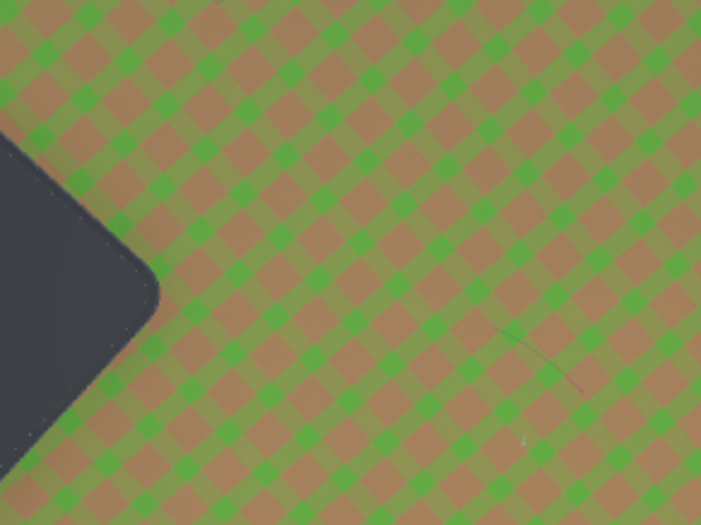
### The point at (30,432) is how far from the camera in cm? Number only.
23.4

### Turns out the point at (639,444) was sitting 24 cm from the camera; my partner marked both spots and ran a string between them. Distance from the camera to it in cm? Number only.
24

